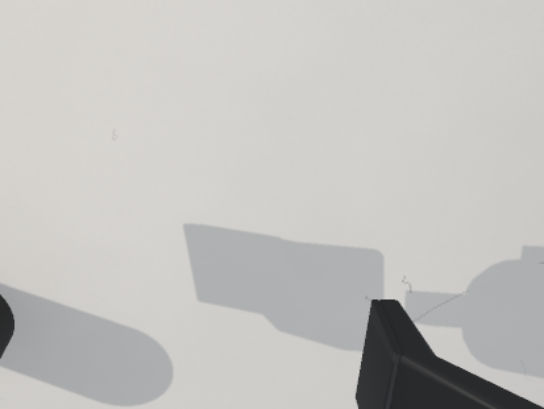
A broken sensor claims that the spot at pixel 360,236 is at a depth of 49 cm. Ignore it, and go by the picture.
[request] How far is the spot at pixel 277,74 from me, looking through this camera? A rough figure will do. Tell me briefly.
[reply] Roughly 13 cm from the viewpoint.
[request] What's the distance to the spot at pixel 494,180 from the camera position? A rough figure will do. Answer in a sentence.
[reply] It's 14 cm away.
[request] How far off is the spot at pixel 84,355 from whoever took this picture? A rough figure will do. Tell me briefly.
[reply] Depth: 17 cm.
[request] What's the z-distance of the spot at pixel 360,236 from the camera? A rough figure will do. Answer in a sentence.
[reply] I'd say 15 cm.
